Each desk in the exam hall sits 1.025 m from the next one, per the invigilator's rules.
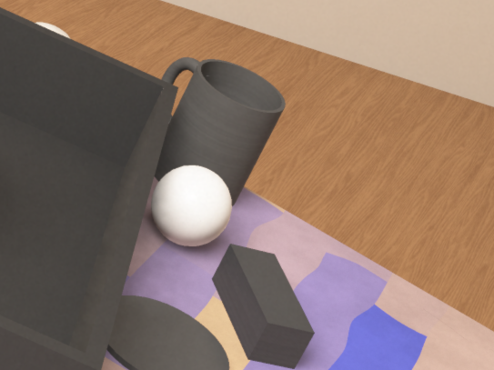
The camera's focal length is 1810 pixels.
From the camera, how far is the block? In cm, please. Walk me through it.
Real size ≈ 9.8 cm
Endpoints: (230, 244), (292, 368)
Size in the image = √((292 - 230)² + (368 - 244)²) = 139 px
Distance from the camera = focal length · real size / size in the image = 1810 · 9.8 / 139 = 127.6 cm
